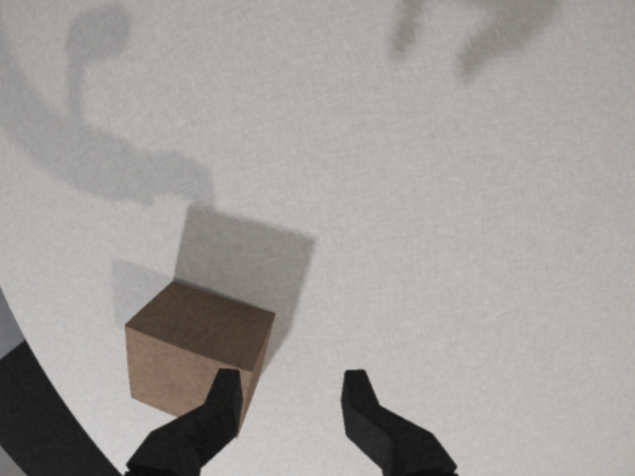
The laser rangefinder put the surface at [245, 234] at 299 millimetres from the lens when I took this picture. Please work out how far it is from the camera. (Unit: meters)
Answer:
Relative to the camera, the surface at [245, 234] sits at a depth of 0.299 m.
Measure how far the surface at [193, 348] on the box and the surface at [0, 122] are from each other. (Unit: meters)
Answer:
A string stretched from the surface at [193, 348] on the box to the surface at [0, 122] would measure 0.418 m.
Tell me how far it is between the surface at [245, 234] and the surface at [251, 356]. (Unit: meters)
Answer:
Measured point to point, the surface at [245, 234] and the surface at [251, 356] are 0.112 m apart.
